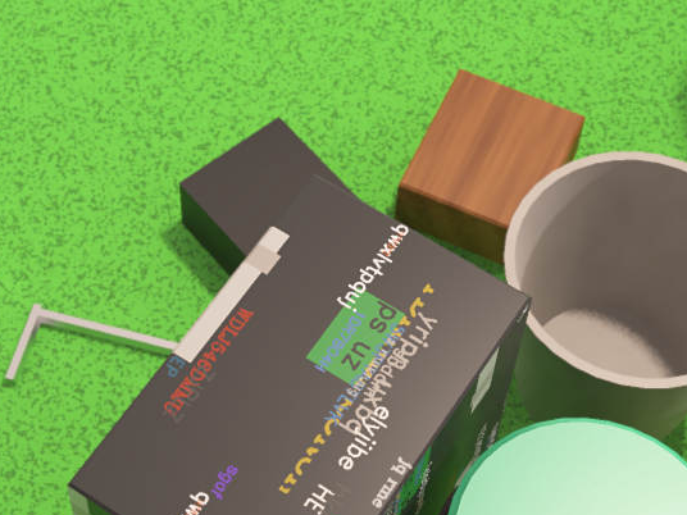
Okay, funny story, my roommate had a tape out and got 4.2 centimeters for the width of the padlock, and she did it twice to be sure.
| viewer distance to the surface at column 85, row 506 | 42.7 centimeters |
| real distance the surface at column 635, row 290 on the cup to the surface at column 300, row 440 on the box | 22 centimeters |
